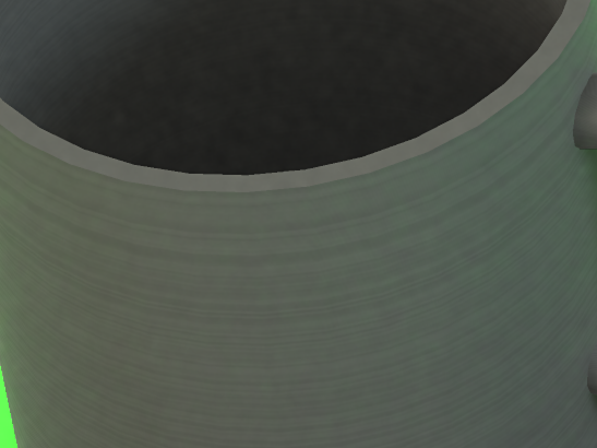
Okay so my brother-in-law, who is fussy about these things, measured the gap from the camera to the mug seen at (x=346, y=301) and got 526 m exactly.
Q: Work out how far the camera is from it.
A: I think there's been a mix-up: it looks like 526 mm, not 526 m.
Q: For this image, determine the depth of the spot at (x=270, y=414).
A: 540 mm.
